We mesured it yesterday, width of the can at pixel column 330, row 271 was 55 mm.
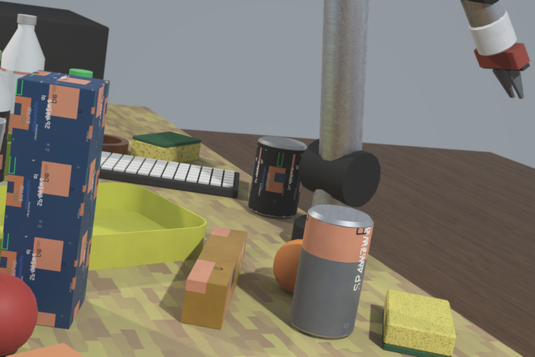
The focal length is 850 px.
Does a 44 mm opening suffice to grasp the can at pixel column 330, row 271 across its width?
No
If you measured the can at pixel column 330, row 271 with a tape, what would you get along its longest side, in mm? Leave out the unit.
112
